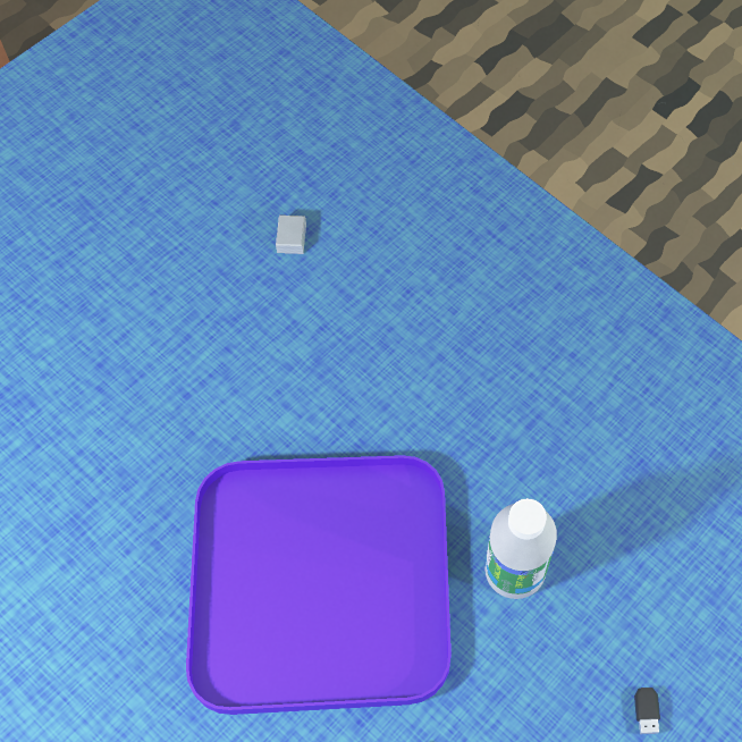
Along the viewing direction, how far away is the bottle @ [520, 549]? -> I'd estimate 105 centimeters.
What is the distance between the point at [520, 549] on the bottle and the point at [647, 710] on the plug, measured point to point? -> About 18.9 centimeters.
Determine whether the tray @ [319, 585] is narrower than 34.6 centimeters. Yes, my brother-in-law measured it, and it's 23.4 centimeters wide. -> Yes.
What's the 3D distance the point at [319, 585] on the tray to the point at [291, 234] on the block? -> Straight line: 37.5 centimeters.
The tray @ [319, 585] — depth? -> Depth: 118.6 centimeters.
